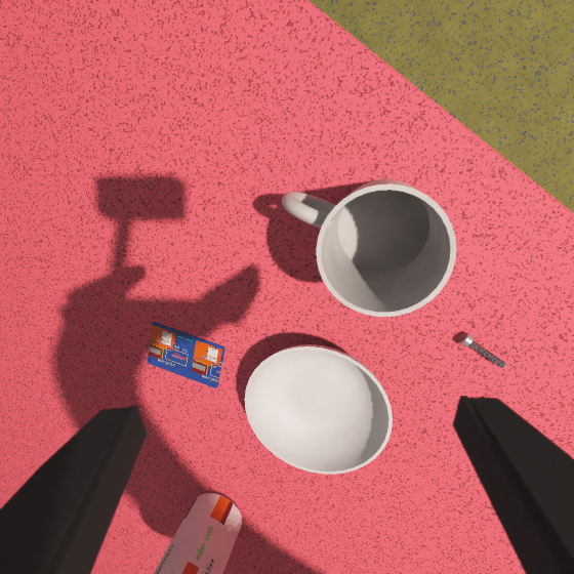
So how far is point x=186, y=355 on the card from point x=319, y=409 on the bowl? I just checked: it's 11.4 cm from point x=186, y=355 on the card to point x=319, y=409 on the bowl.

11.4 cm

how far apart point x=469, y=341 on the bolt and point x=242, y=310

15.4 cm

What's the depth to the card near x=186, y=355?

28.9 cm

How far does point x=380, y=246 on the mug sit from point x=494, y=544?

24.9 cm

